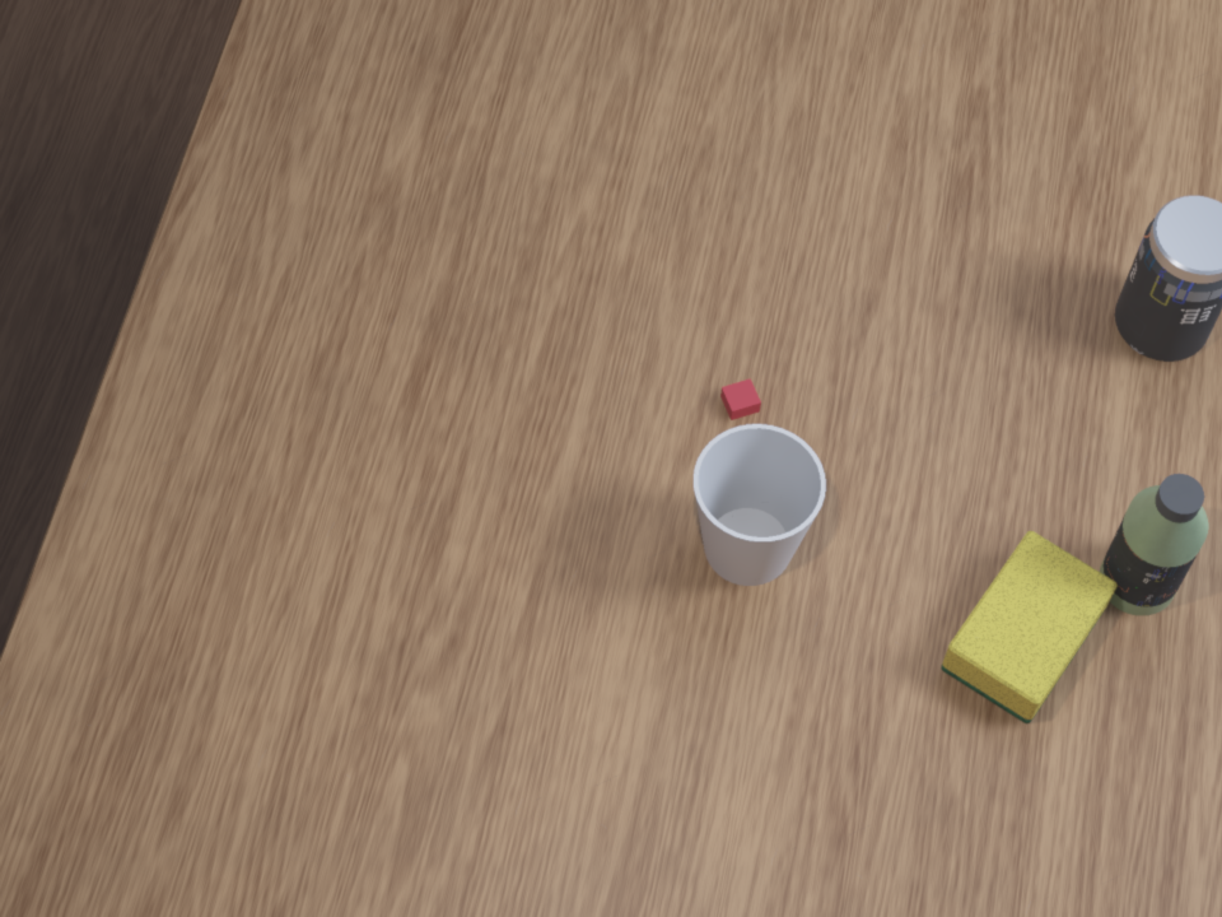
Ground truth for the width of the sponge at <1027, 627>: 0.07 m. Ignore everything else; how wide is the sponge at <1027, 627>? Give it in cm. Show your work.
Real size = 7.0 cm, as given
No estimate is needed, so the answer is 7.0 cm.
